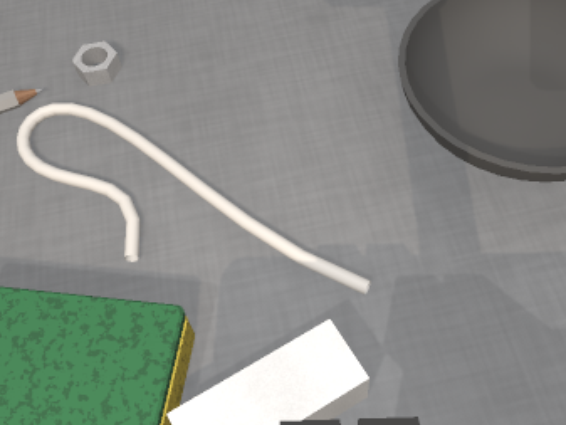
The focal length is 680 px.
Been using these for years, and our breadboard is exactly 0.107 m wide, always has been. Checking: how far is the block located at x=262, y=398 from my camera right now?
0.229 m
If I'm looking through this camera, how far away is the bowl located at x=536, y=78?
0.315 m
